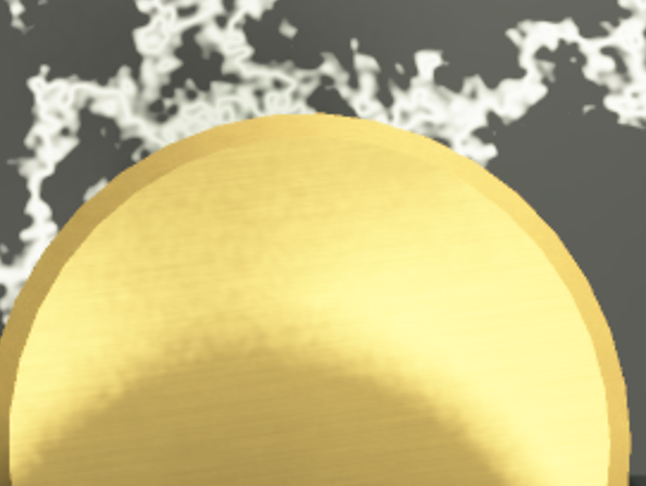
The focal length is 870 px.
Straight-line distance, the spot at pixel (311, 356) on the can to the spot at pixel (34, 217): 5.1 inches.
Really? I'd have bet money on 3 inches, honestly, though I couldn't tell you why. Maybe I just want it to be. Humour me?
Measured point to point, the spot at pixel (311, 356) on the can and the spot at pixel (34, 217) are 5.1 inches apart.
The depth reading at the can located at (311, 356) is 3.8 inches.
